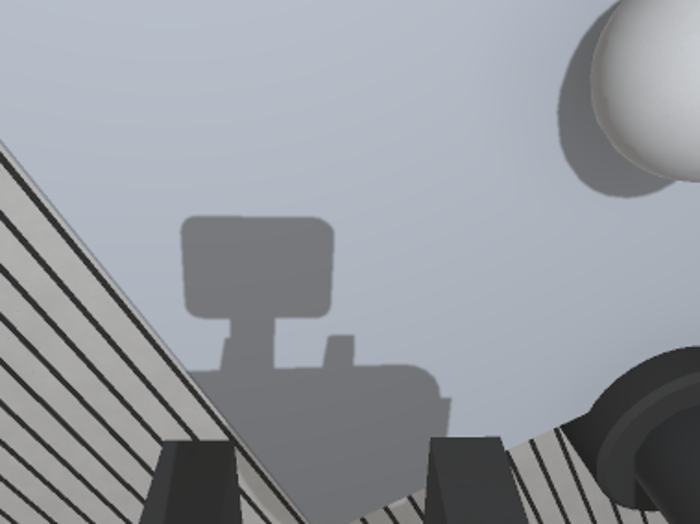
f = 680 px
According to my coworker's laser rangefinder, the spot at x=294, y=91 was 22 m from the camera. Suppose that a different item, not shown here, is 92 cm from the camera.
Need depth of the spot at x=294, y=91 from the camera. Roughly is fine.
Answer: Roughly 22 cm. The 22 m figure must have the wrong number or unit.
